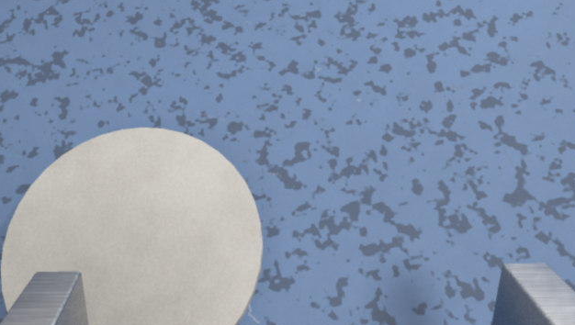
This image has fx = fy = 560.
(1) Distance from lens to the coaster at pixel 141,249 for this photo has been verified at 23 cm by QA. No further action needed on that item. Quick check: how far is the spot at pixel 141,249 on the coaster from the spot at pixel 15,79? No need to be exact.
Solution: around 12 cm
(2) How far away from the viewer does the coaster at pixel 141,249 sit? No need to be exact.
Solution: 23 cm
